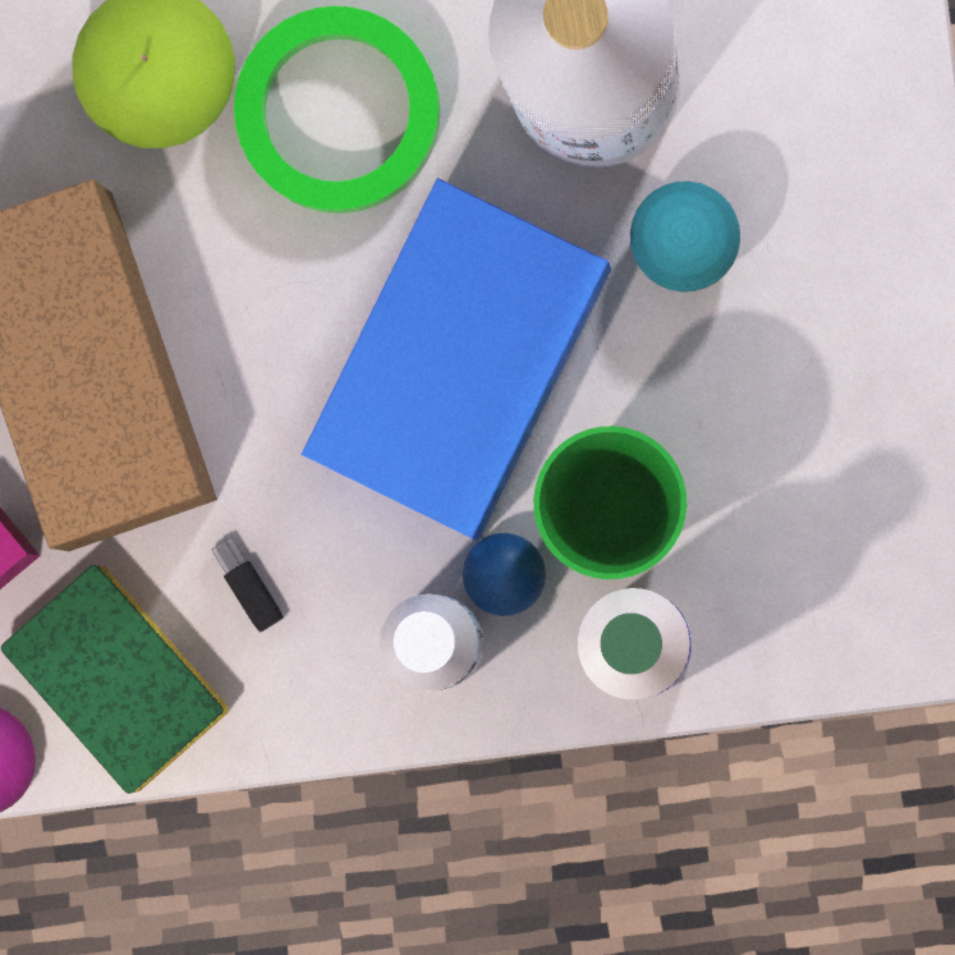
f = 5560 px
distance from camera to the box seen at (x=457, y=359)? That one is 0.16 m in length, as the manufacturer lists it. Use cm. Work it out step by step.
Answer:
Real span ≈ 16.0 cm (as stated)
Edge pixels: (389, 498), (525, 221)
Apparent span = sqrt((525 - 389)^2 + (498 - 221)^2) = 309 px
Depth = focal length * real span / apparent span = 5560 * 16.0 / 309 = 287.9 cm
